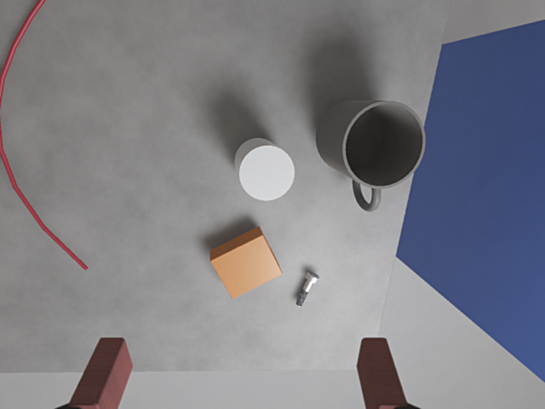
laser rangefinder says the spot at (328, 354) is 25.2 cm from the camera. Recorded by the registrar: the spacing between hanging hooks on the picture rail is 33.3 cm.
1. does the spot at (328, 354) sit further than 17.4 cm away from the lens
Yes.
